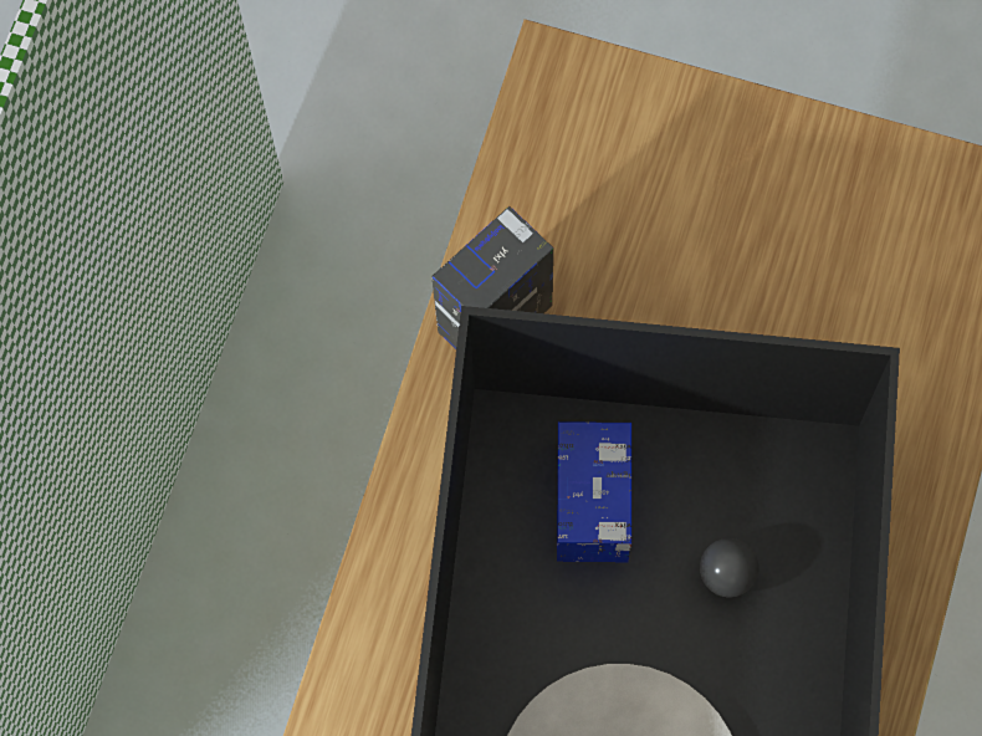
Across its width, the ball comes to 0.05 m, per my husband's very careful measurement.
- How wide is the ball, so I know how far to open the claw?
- 0.05 m
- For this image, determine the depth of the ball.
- about 2.04 m
